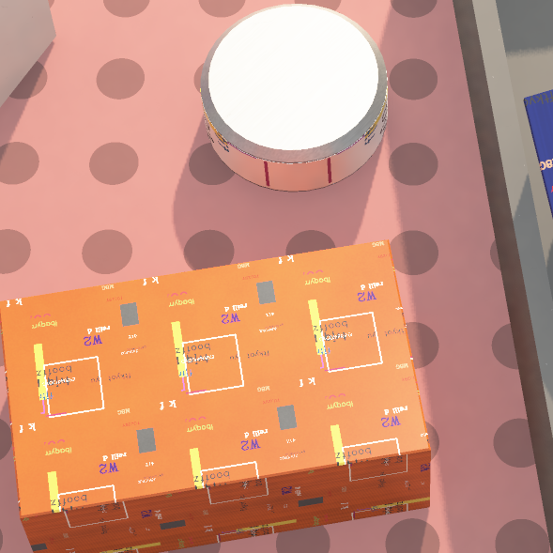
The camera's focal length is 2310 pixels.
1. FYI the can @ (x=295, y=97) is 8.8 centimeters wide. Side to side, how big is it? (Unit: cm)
Based on your figure, 8.8 centimetres.
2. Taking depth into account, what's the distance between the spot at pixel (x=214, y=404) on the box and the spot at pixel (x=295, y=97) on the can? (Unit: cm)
I get 17.6 centimetres.
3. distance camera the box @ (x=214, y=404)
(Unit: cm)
The camera is 97.9 centimetres from the box @ (x=214, y=404).
